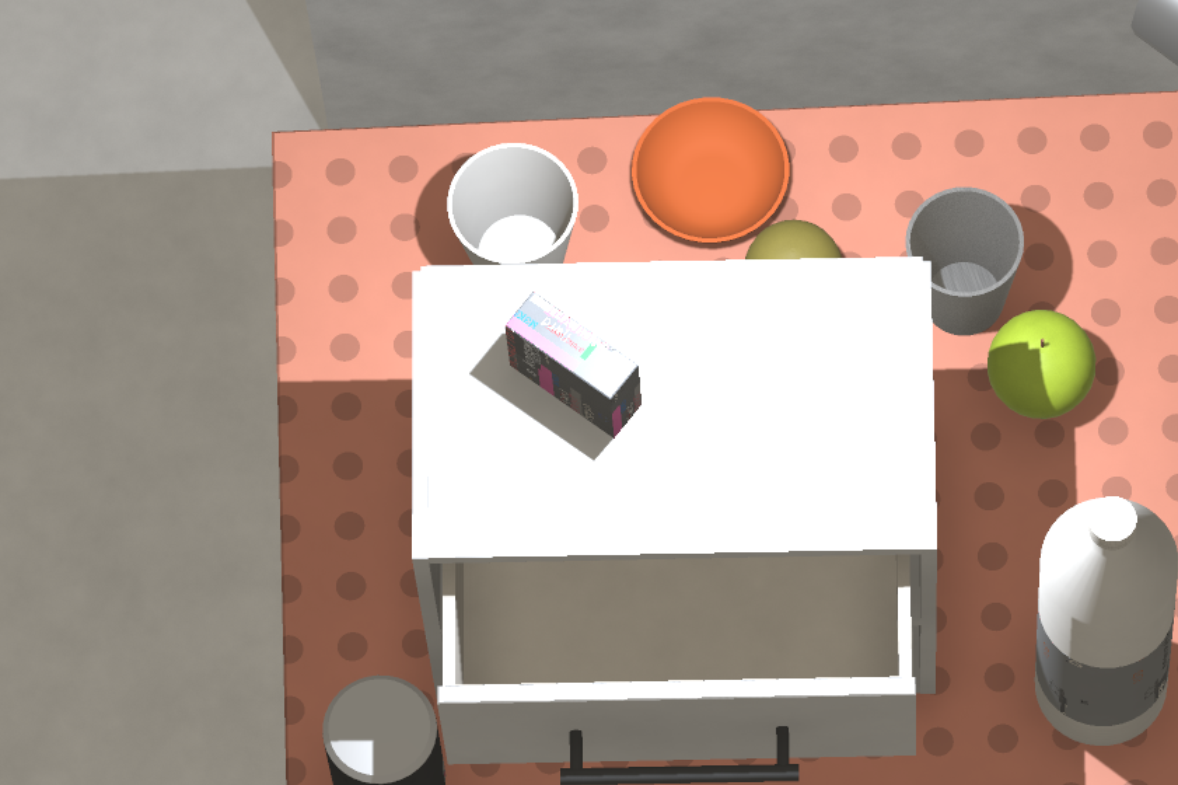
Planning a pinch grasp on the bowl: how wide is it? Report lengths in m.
0.11 m.

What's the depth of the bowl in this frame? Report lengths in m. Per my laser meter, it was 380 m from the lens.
380 m can't be right. It looks like about 5.21 m.

